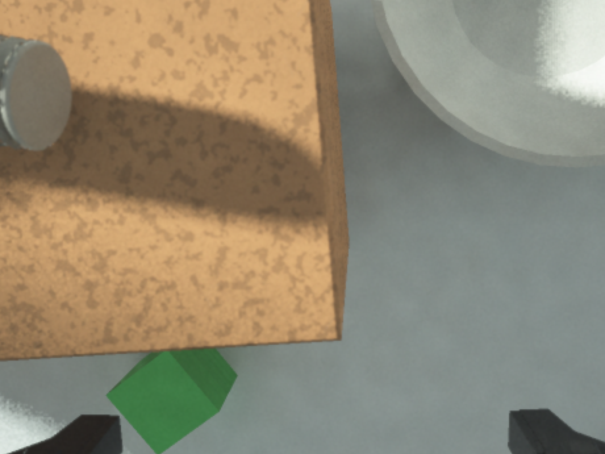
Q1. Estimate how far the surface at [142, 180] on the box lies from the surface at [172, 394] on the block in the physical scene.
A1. Roughly 10 cm

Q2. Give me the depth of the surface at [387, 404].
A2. Roughly 19 cm

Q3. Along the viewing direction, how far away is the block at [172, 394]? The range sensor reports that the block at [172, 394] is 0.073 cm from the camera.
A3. That 0.073 cm doesn't fit this picture. I'd estimate 17 cm.

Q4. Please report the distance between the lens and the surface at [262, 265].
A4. Roughly 9 cm

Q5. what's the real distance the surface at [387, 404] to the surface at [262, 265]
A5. Roughly 12 cm

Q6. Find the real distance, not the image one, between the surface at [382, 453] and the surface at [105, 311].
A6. Roughly 14 cm

